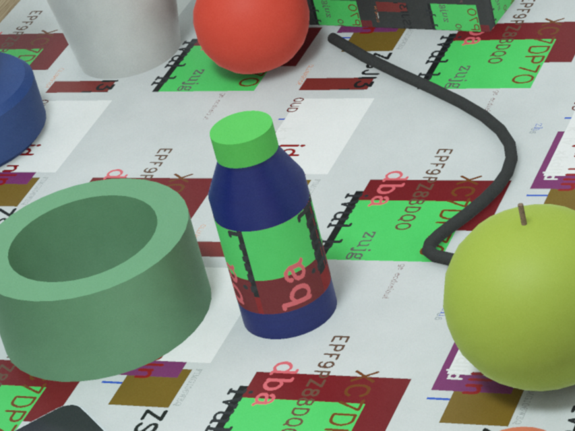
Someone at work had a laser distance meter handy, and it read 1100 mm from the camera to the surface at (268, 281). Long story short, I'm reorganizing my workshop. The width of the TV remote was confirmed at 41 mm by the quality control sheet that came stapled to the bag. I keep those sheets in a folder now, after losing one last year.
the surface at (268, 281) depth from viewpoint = 1100 mm
